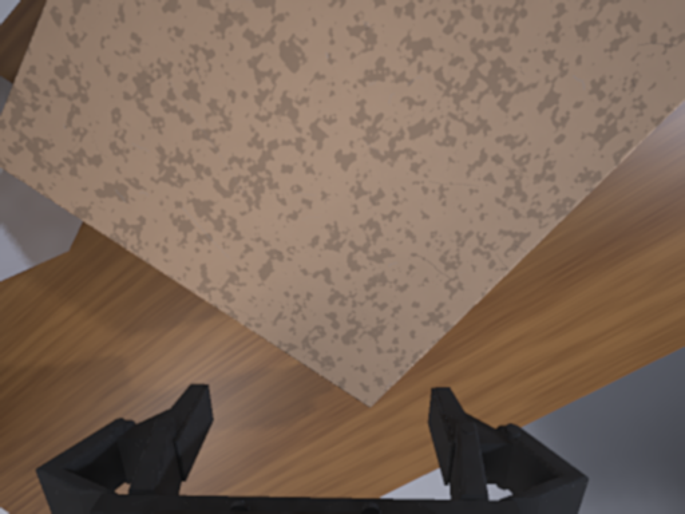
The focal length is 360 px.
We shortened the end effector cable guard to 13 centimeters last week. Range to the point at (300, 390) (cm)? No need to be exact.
19 centimeters

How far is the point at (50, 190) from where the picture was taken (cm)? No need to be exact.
8 centimeters

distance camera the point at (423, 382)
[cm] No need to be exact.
19 centimeters

